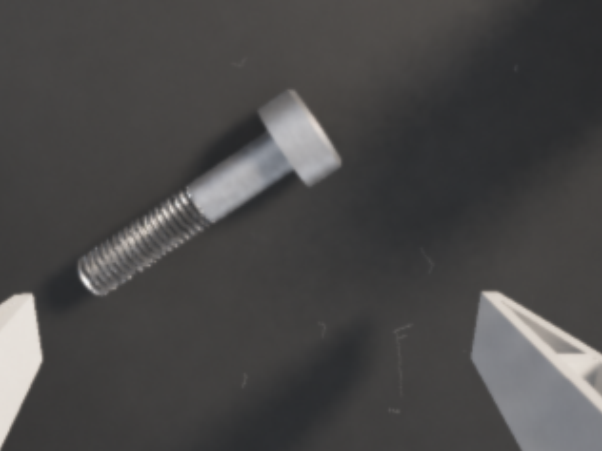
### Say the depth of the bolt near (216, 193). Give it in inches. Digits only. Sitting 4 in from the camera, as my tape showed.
4

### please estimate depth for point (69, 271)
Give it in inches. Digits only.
4.7

